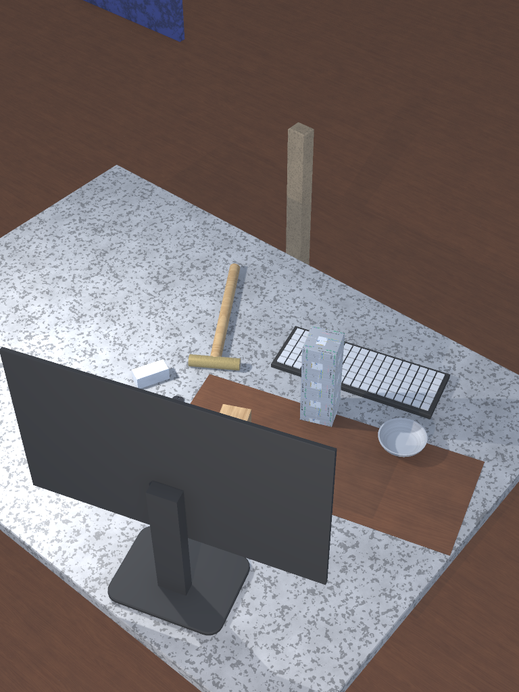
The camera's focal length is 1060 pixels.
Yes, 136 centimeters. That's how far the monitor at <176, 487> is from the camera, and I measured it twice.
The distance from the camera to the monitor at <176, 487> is 136 centimeters.
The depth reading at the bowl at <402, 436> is 171 centimeters.
